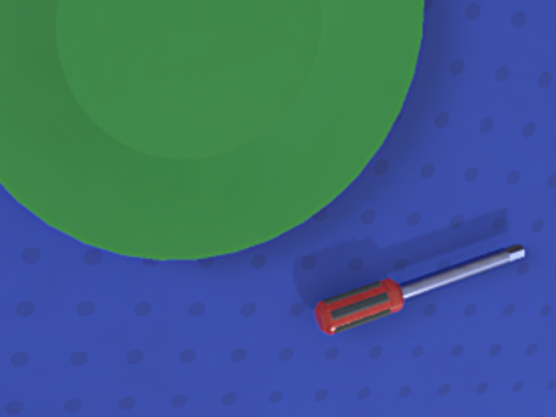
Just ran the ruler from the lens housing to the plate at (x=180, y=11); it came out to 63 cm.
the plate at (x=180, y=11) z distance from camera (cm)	63
